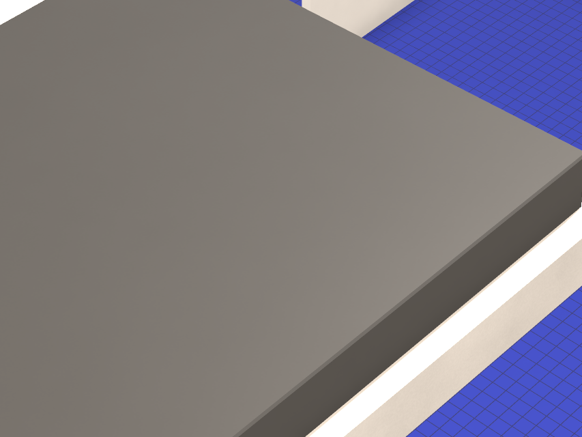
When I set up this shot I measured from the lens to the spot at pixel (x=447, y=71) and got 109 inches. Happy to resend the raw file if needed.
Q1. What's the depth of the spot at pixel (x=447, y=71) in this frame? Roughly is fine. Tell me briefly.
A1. That's 109 inches.

